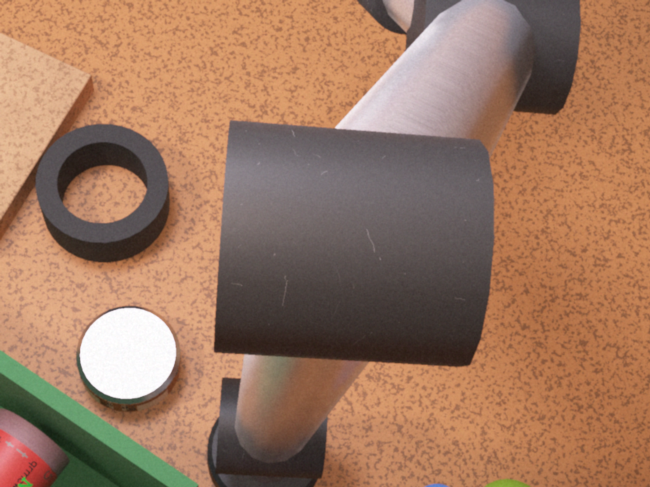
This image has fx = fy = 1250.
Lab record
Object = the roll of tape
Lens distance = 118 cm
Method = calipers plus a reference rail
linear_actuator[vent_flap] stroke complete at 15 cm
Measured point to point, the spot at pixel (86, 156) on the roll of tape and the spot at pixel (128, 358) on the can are 21 cm apart.
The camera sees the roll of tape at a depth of 118 cm.
